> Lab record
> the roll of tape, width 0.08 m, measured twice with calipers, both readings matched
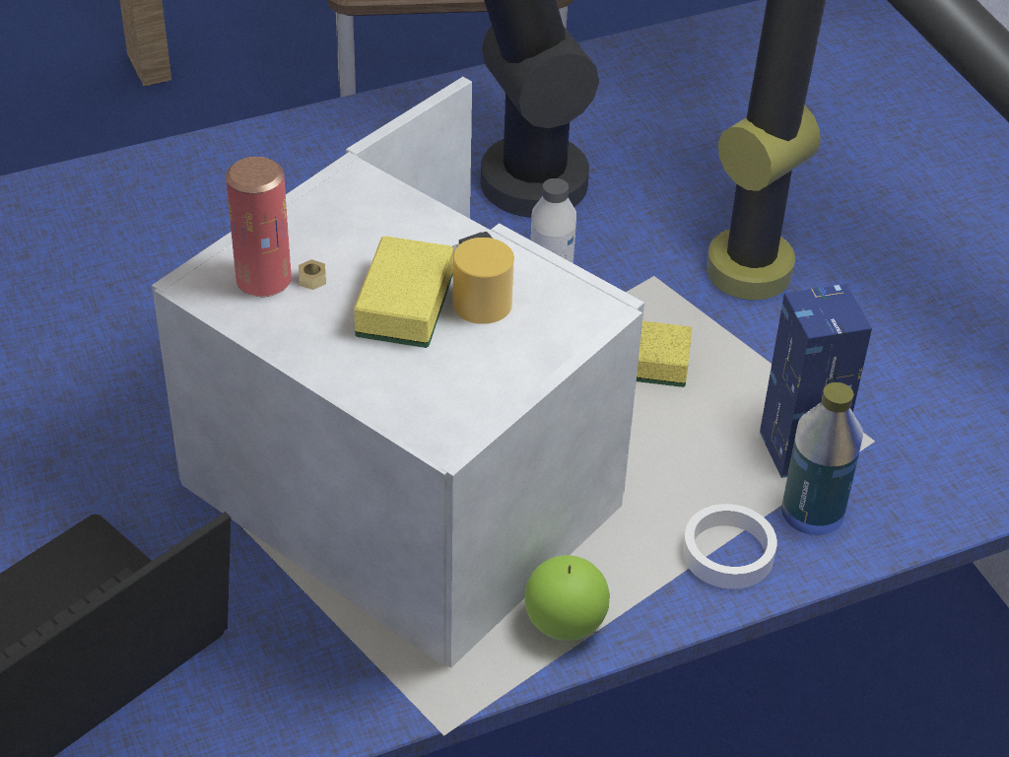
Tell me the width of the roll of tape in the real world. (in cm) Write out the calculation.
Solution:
True size = 8.0 cm (your figure)
There's nothing to calculate: the width is 8.0 cm.
